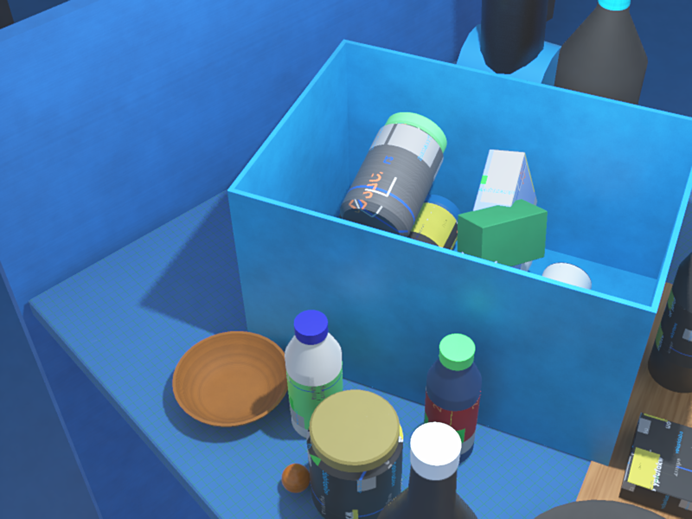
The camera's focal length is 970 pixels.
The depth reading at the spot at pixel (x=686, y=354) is 93.2 cm.
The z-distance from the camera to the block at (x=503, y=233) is 88.9 cm.
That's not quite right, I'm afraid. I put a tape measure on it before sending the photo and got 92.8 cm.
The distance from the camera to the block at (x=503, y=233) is 92.8 cm.
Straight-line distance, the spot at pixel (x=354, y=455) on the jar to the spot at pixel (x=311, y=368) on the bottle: 10.3 cm.
